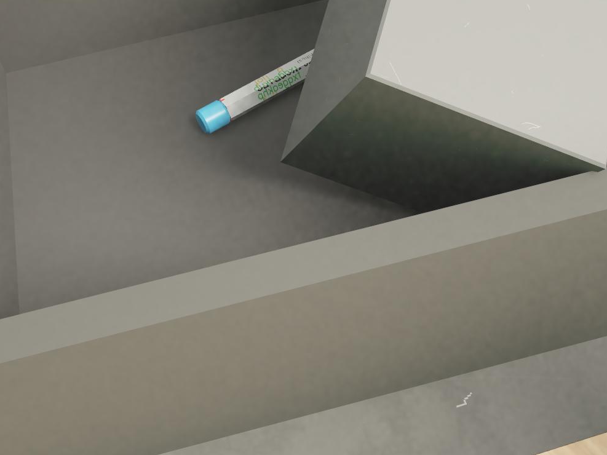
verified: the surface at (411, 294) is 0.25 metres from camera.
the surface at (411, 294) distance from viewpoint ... 0.25 metres.
